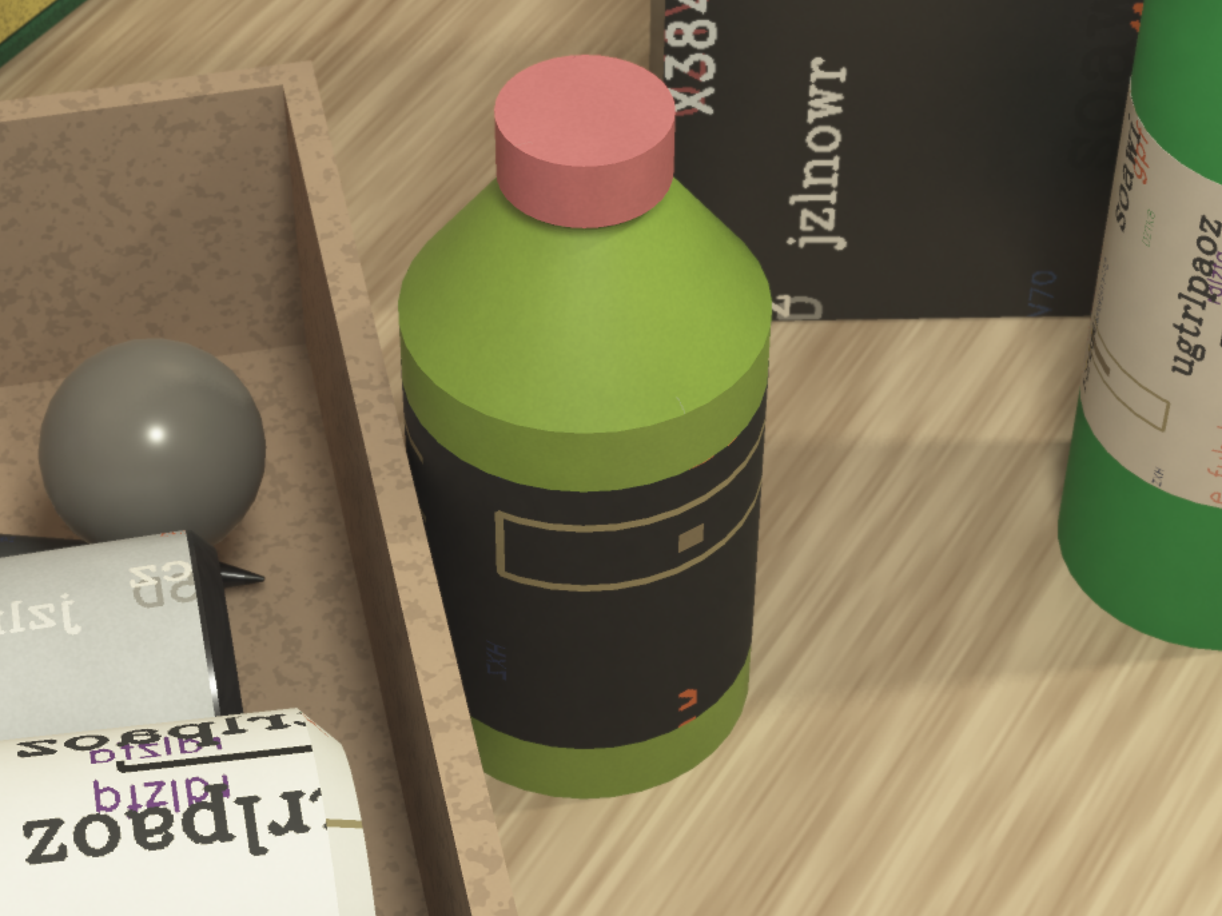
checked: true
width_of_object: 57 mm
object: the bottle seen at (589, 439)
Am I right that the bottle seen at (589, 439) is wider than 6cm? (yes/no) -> No
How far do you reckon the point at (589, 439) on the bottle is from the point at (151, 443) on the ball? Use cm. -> 7.9
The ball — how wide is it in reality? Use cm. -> 3.7
